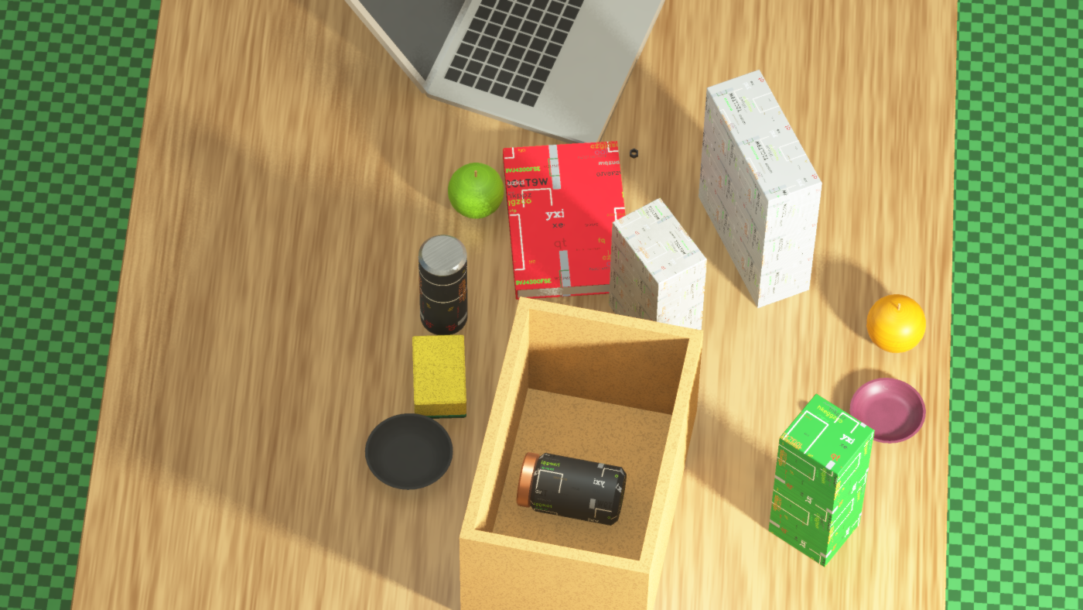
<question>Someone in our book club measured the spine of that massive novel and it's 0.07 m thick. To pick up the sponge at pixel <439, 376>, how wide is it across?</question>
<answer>Maybe 0.06 m.</answer>
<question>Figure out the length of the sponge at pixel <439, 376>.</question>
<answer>It's 0.09 m long.</answer>
